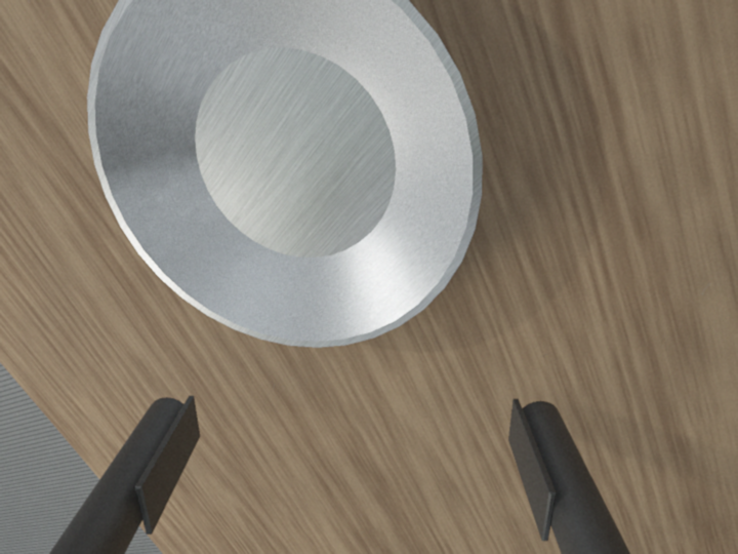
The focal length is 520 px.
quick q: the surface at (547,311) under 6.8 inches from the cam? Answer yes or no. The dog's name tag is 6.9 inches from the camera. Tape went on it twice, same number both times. no
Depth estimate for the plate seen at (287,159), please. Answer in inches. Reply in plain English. Around 8 inches.
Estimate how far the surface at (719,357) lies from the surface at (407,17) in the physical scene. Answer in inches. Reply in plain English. Roughly 6.8 inches in a straight line.
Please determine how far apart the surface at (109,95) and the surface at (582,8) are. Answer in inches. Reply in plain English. roughly 6.4 inches
